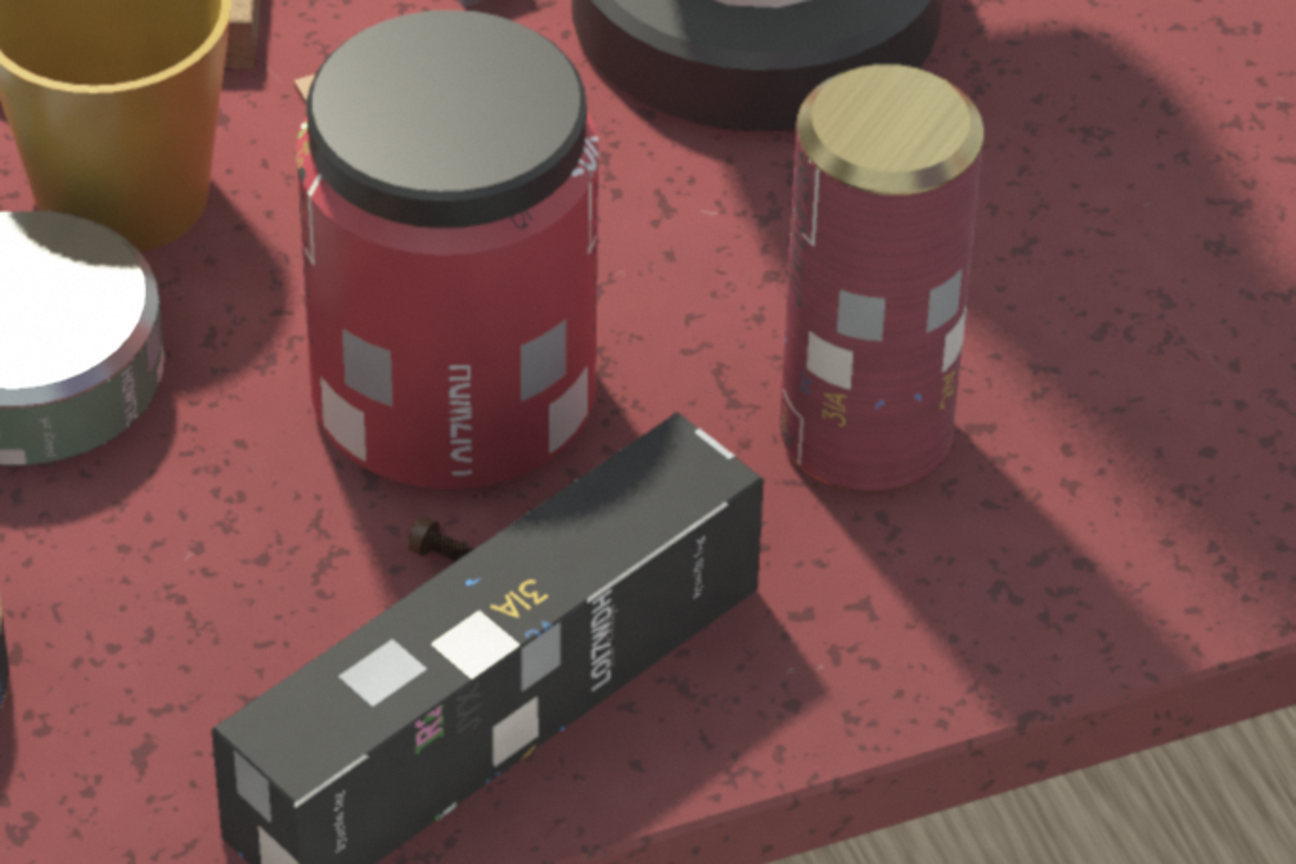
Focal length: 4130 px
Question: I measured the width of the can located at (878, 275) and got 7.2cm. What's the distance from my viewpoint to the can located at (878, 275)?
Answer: It's 165.6cm away.

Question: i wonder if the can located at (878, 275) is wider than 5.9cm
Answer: yes

